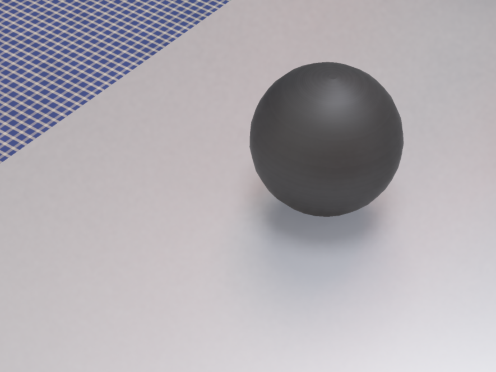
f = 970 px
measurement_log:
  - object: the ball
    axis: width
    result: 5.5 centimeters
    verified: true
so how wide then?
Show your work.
True span ≈ 5.5 cm (as stated)
No estimate is needed, so the answer is 5.5 cm.
